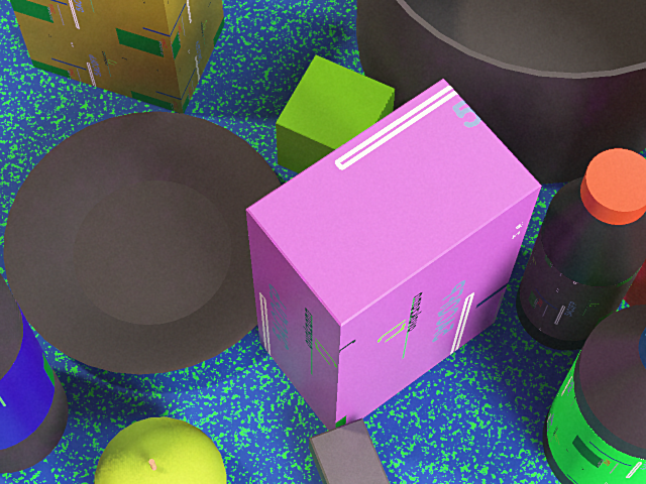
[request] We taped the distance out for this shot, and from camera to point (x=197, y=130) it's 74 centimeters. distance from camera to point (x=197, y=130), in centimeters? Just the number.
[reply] 74
